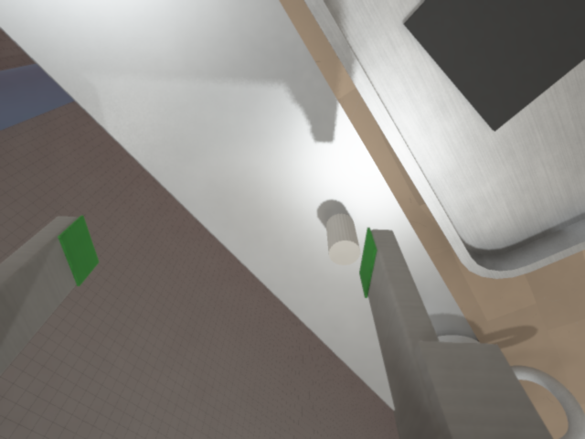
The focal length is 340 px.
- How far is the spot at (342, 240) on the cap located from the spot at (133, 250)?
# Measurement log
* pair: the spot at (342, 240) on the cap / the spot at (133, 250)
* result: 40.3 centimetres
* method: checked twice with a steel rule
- 40.3 centimetres
